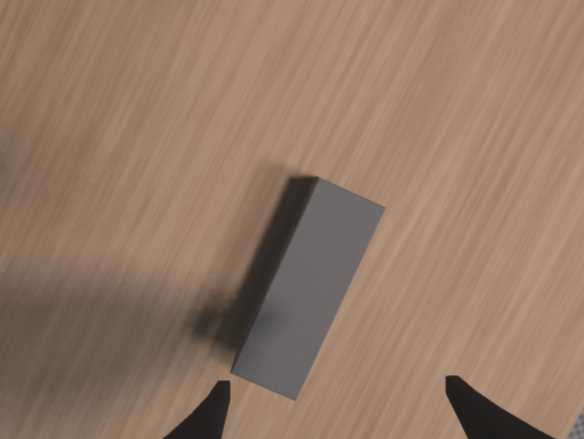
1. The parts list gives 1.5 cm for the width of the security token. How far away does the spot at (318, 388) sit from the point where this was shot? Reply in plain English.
Close to 34.8 cm.
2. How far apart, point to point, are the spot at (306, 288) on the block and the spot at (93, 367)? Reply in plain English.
About 16.4 cm apart.
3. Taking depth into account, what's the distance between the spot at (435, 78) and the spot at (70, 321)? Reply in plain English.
It comes to 29.1 cm.
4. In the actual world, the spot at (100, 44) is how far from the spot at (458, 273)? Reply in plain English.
27.8 cm or so.
